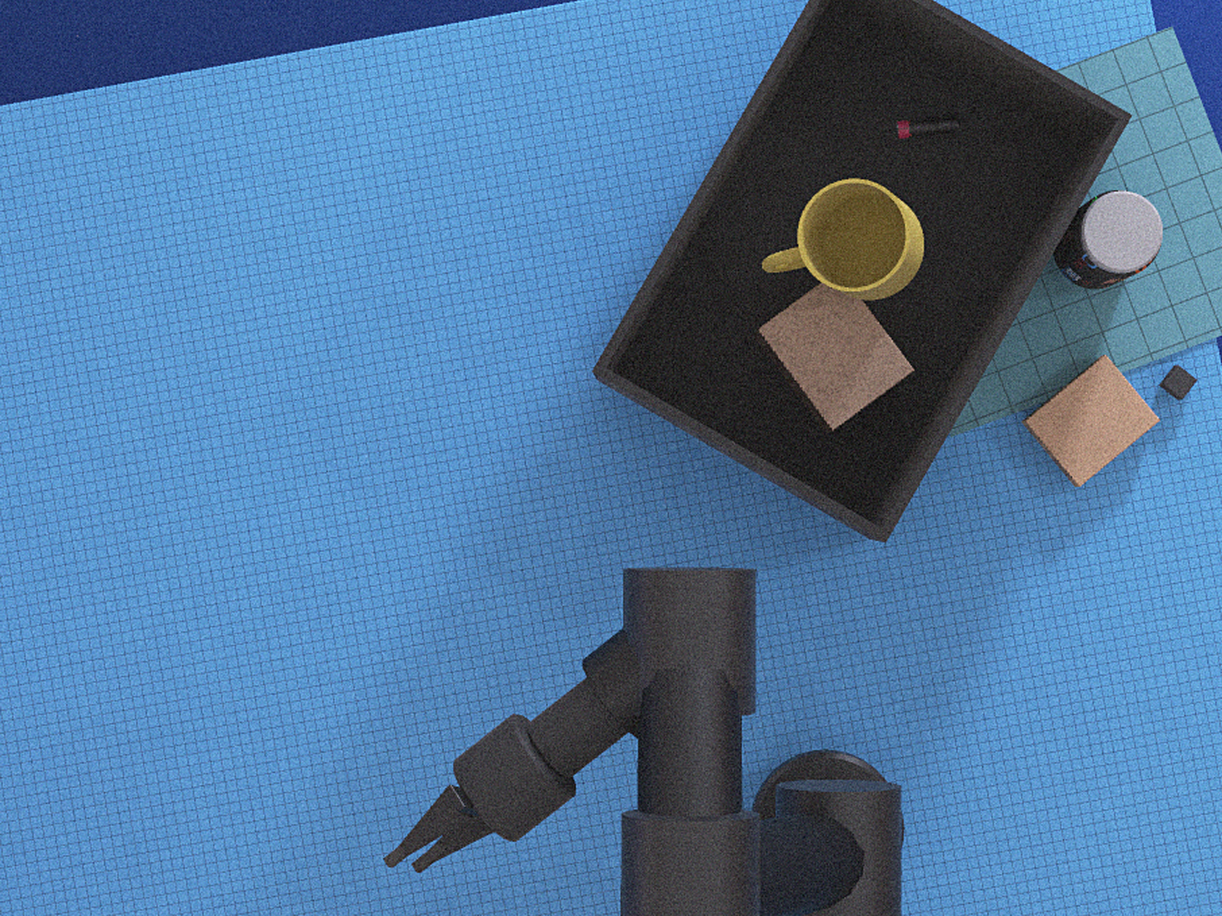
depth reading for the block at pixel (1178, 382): 232 centimetres
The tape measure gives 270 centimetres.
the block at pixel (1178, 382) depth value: 270 centimetres
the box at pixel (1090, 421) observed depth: 269 centimetres
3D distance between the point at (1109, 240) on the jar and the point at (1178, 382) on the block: 22 centimetres
